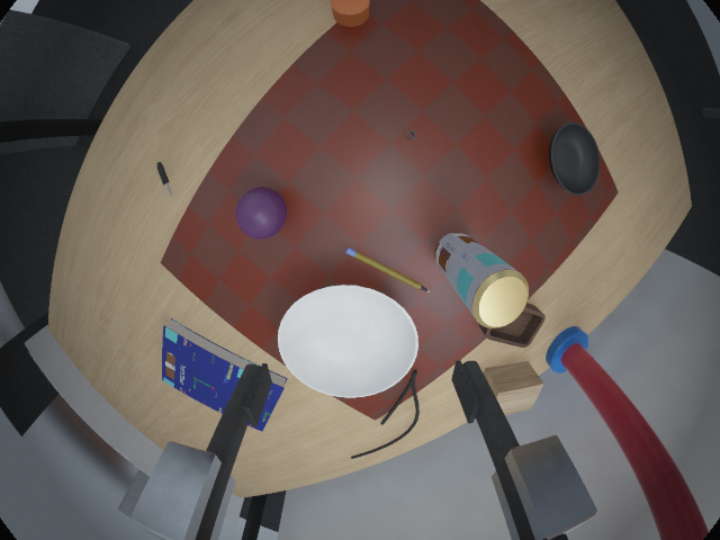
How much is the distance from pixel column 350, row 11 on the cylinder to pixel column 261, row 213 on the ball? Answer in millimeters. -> 238 millimetres
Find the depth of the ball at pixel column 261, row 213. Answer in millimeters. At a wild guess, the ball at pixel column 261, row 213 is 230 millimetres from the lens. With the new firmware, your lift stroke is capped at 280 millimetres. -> 250 millimetres
